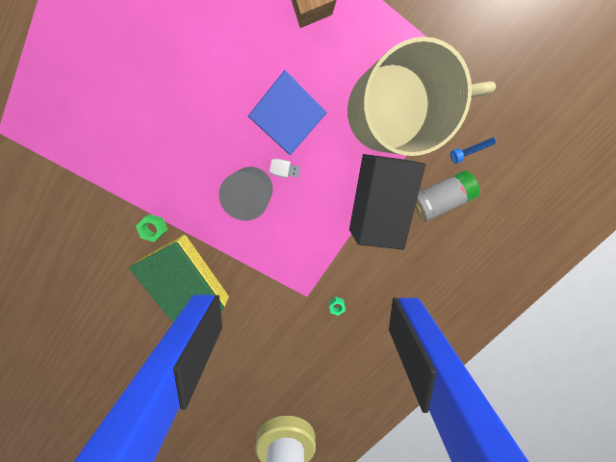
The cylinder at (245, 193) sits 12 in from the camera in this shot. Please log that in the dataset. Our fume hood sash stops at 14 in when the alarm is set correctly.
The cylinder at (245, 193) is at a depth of 12 in.
